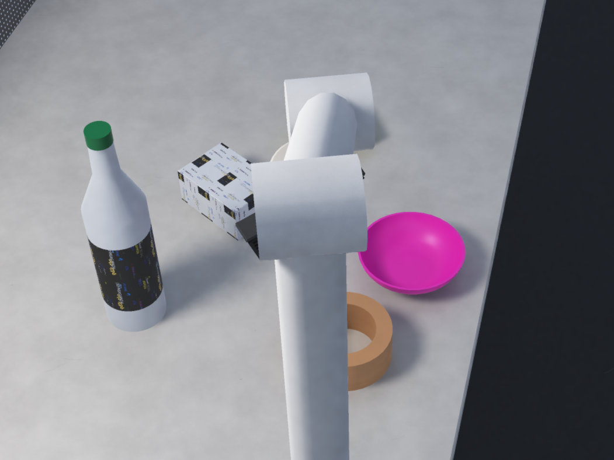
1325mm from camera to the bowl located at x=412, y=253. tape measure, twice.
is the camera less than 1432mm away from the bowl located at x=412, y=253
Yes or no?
yes
